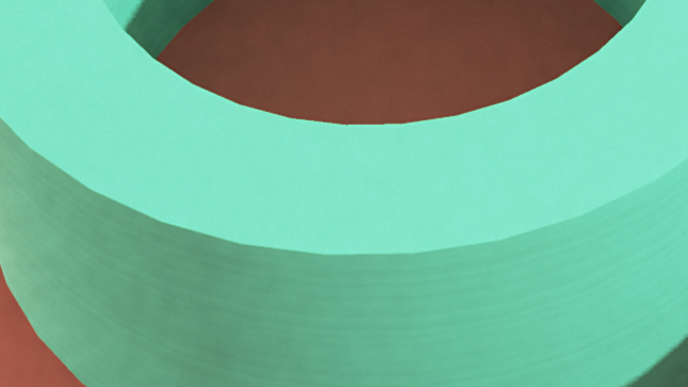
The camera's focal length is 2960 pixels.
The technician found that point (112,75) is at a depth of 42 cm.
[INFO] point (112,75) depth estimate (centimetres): 42
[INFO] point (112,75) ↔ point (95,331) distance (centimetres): 4.2
